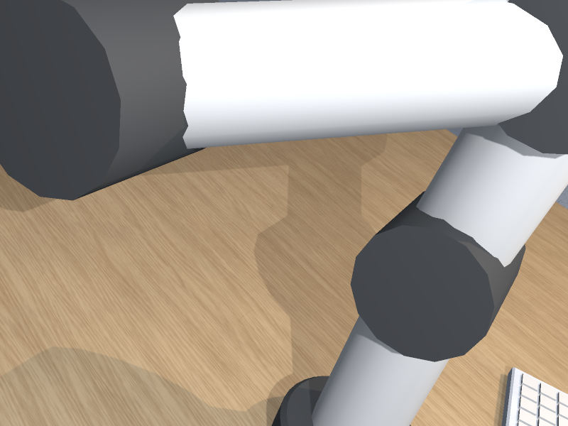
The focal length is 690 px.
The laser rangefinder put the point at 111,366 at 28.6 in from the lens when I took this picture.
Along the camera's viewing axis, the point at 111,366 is 28.6 in out.
